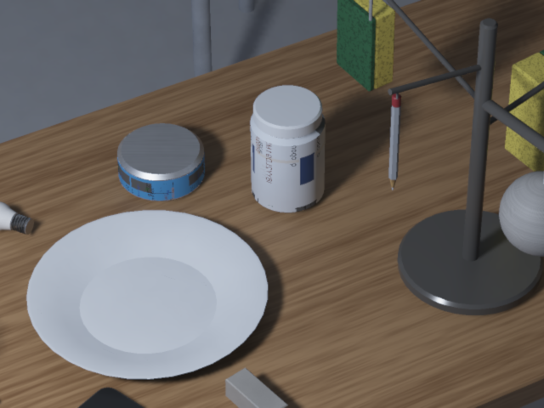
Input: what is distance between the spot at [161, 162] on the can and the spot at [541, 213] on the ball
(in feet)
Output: Around 1.4 ft
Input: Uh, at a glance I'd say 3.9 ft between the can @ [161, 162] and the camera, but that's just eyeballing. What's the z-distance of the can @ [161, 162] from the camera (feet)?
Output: Around 6.6 ft
